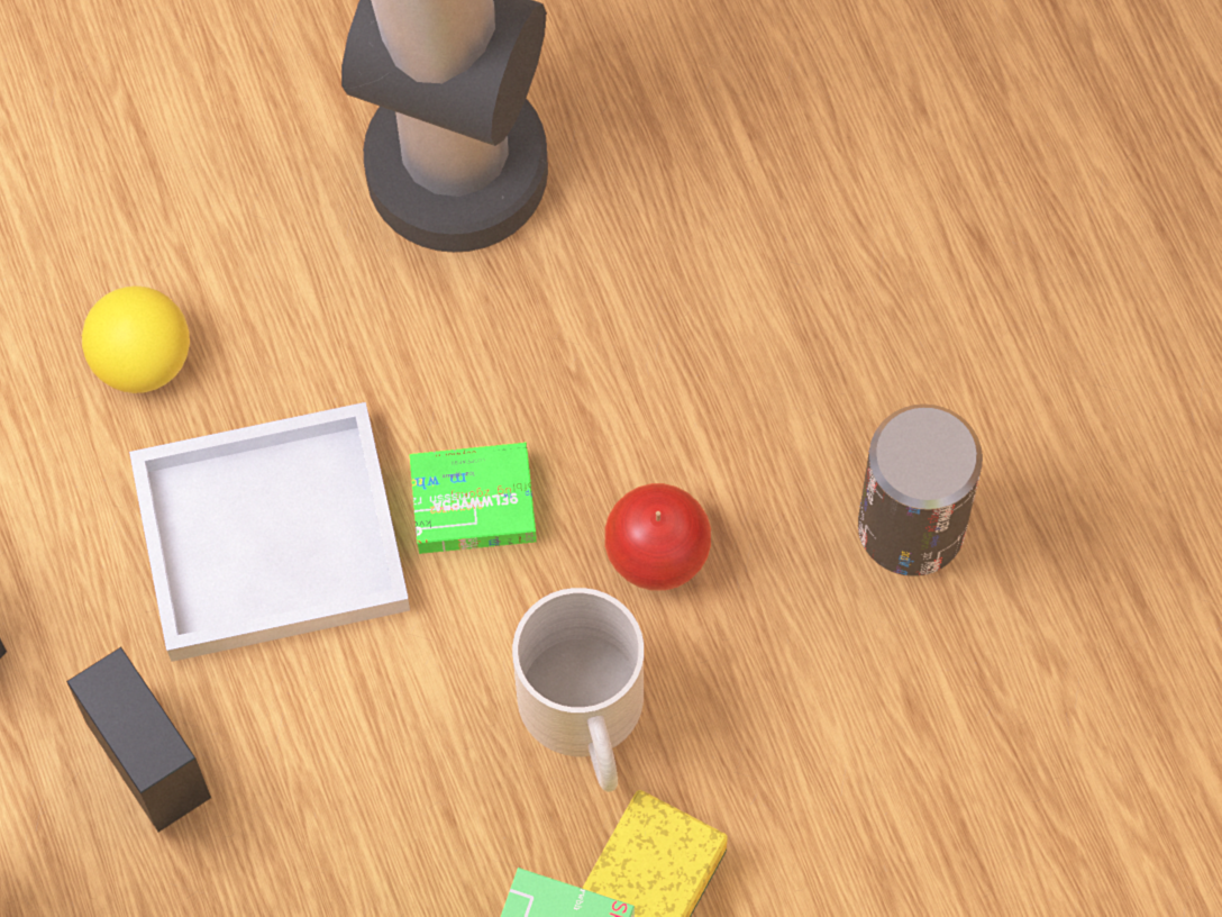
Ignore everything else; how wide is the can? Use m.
~0.06 meters.
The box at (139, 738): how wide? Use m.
~0.04 meters.
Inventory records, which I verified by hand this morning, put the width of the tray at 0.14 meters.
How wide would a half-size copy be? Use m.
0.07 meters.
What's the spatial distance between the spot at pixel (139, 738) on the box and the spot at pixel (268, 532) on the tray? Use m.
~0.18 meters.
